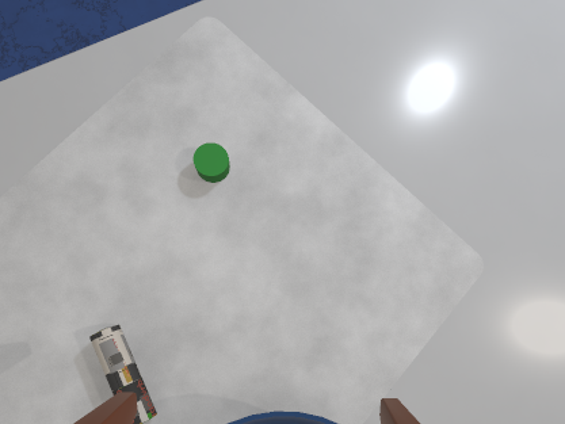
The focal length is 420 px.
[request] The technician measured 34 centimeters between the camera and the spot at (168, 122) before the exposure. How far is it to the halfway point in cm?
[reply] 17 centimeters
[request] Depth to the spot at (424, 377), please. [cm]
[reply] Roughly 30.6 centimeters
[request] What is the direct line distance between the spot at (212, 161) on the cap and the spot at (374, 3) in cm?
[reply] Roughly 20.3 centimeters
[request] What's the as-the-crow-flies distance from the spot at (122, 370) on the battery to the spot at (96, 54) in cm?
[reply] Roughly 24 centimeters
